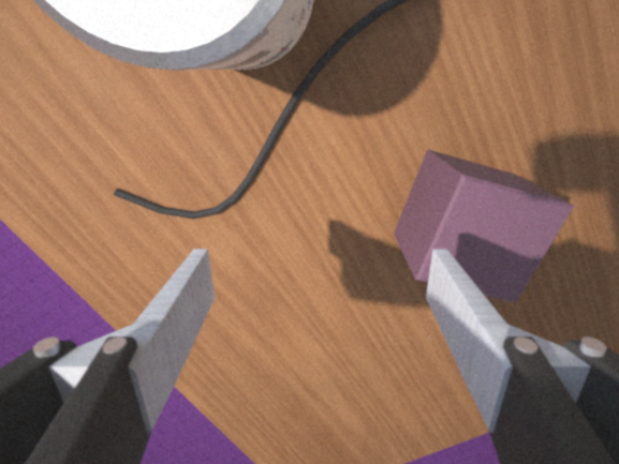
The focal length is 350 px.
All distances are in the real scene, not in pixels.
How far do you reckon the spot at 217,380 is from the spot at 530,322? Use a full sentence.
The segment joining the spot at 217,380 and the spot at 530,322 has a length of 9.5 inches.

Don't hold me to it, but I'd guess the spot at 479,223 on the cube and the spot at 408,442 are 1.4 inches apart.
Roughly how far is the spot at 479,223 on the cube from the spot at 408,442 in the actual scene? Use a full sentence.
The 3D distance between the spot at 479,223 on the cube and the spot at 408,442 comes to 9.5 inches.

